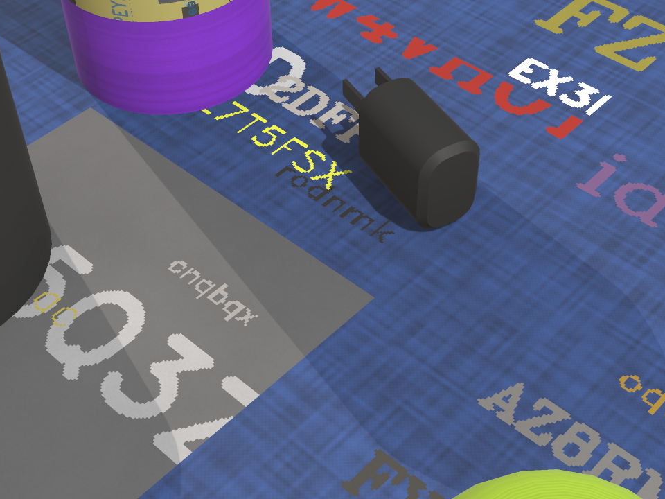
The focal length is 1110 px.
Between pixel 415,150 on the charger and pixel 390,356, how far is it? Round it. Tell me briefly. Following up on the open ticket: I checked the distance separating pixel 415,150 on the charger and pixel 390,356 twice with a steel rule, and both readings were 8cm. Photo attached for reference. Based on your figure, 8cm.
